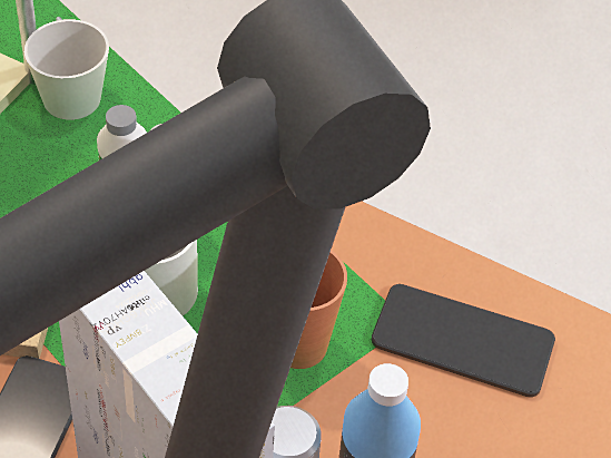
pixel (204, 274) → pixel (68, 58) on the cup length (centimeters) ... 32
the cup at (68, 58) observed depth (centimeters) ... 156
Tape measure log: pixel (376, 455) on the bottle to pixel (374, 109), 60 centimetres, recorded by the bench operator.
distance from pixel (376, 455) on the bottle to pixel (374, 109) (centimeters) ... 60
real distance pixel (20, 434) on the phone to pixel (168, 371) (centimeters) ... 33
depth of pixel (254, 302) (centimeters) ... 70
